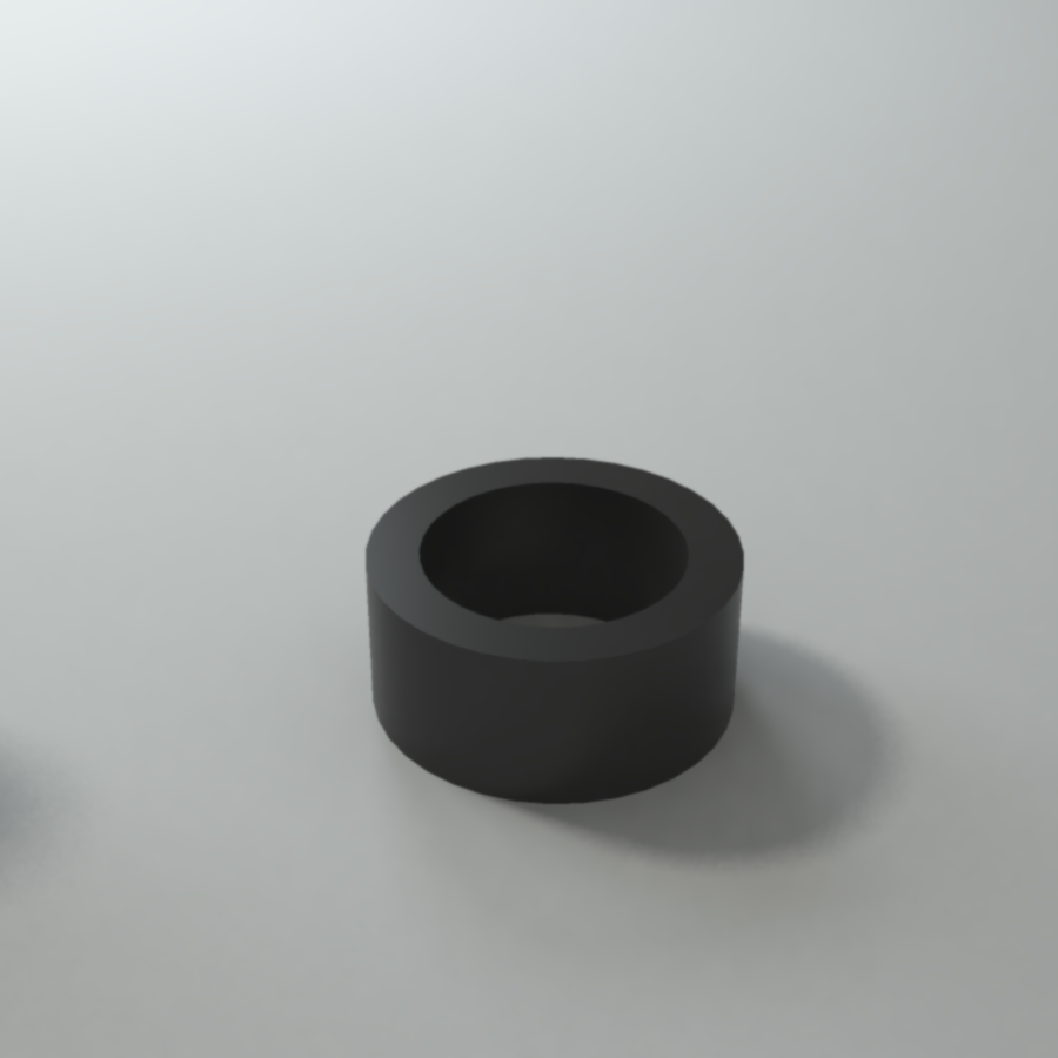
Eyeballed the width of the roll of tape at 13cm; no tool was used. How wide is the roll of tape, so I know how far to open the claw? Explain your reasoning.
Depth ≈ 50.6 cm
Edge pixels: (369, 630), (738, 630)
Size in the image = 738 - 369 = 369 px
Focal length ≈ 1830 px
True size = depth * size in the image / focal length = 50.6 * 369 / 1830 = 10.2 cm
